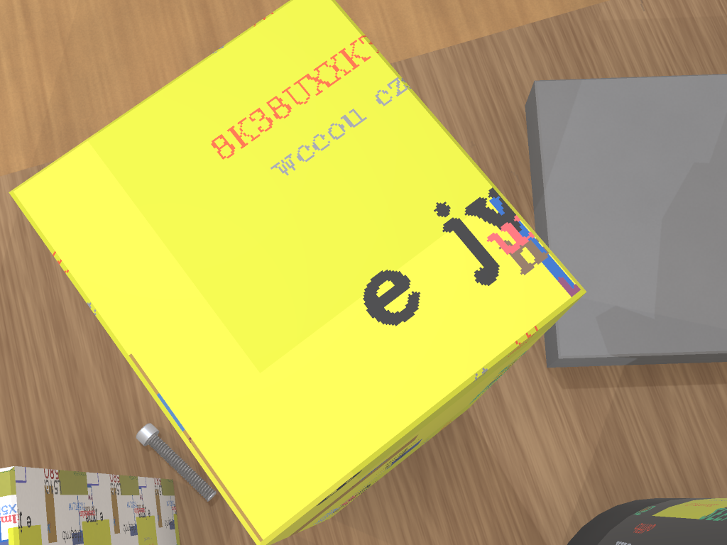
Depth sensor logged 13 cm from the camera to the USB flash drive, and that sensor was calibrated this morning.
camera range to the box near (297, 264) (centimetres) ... 14
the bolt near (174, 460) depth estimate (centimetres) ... 33
